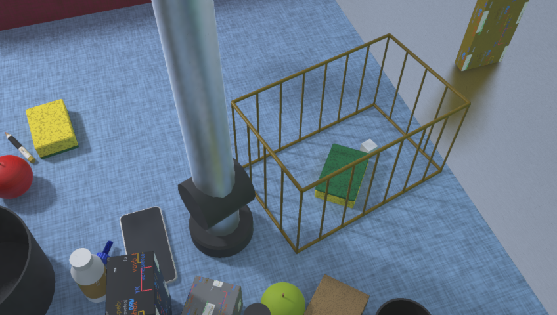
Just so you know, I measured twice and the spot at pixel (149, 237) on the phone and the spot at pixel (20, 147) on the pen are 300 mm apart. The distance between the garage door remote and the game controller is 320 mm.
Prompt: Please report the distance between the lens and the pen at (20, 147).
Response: Relative to the camera, the pen at (20, 147) sits at a depth of 893 mm.

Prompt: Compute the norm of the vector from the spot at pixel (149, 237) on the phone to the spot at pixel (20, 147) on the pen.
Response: As the crow flies, the spot at pixel (149, 237) on the phone to the spot at pixel (20, 147) on the pen is 300 mm.

